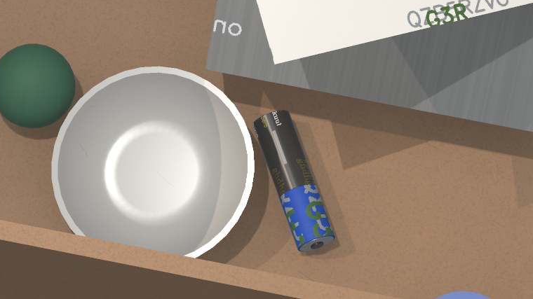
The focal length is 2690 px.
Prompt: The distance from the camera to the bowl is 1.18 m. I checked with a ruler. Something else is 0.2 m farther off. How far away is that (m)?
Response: 1.38 m.

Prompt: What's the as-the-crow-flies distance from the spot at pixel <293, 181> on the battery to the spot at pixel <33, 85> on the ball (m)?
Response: 0.12 m.

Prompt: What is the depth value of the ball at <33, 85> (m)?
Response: 1.16 m.

